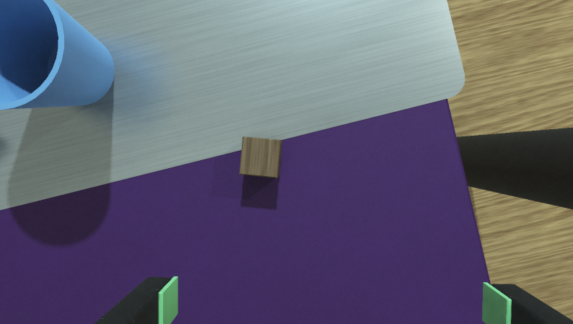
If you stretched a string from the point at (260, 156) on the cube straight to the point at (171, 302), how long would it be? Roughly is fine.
roughly 6 inches

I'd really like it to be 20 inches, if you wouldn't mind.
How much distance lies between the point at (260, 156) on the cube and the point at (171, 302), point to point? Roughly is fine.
roughly 6 inches

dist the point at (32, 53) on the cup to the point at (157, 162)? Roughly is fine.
roughly 4 inches

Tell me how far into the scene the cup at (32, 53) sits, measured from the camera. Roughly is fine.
roughly 12 inches

